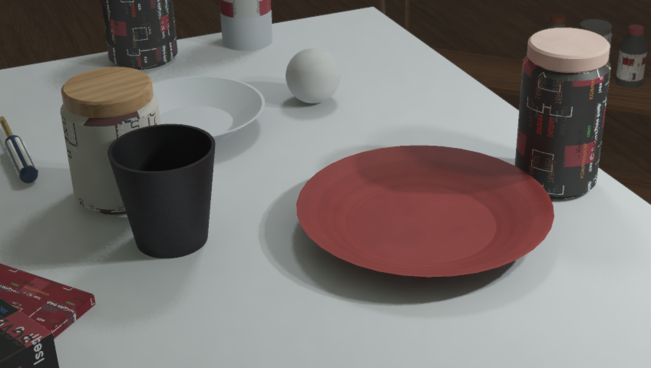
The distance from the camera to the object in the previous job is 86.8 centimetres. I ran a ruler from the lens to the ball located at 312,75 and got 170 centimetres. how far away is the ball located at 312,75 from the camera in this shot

170 centimetres

